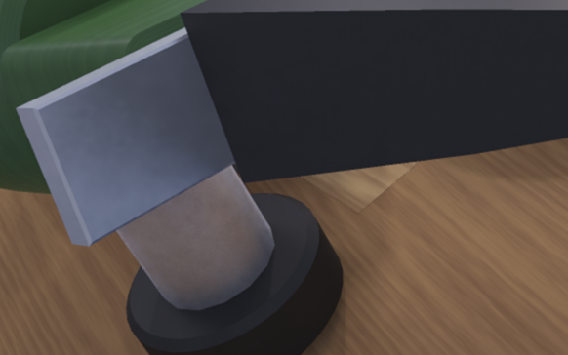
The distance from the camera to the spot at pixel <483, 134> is 18 cm.
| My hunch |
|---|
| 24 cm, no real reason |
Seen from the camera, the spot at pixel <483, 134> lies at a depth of 18 cm.
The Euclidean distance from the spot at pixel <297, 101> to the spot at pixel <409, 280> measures 41.7 cm.
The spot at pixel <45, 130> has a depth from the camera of 20 cm.
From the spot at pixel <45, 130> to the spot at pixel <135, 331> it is 42.6 cm.
